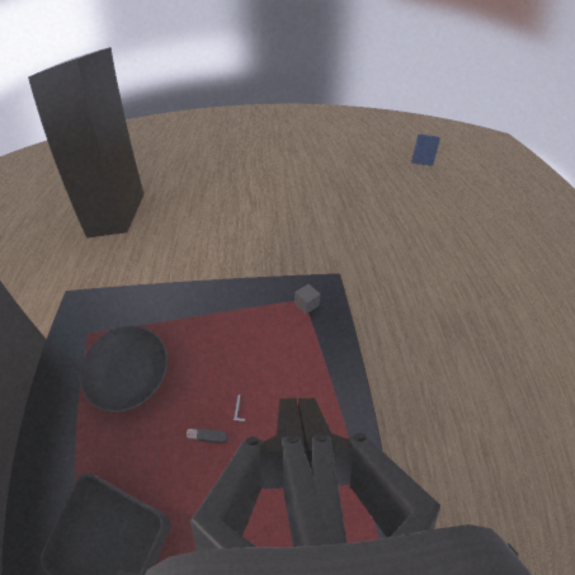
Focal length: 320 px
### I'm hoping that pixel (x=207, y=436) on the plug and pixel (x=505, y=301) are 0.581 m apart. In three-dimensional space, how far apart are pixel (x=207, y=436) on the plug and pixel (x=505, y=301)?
~1.934 m

